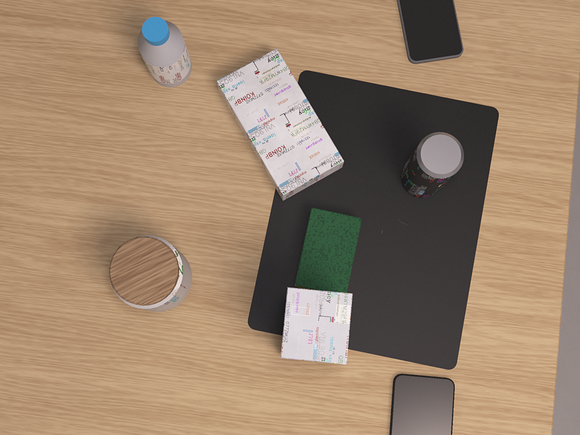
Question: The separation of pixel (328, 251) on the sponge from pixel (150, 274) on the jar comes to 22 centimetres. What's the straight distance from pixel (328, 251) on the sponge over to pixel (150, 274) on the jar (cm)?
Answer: 22

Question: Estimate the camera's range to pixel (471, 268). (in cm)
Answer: 101.2

